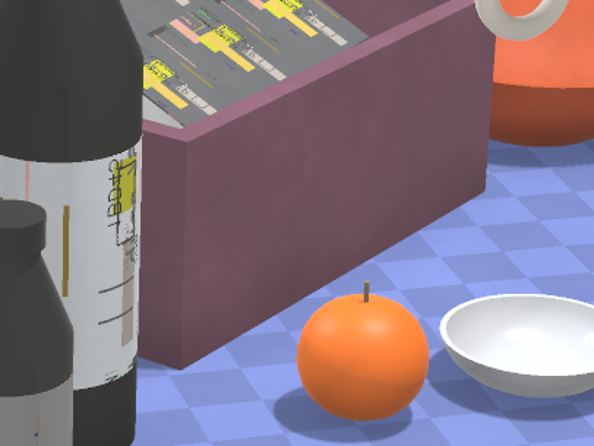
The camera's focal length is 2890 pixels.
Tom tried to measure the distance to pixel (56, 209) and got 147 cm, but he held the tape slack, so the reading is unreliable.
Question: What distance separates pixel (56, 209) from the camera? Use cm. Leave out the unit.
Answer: 126.4

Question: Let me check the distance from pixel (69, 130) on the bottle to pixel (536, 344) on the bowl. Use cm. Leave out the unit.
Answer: 31.1

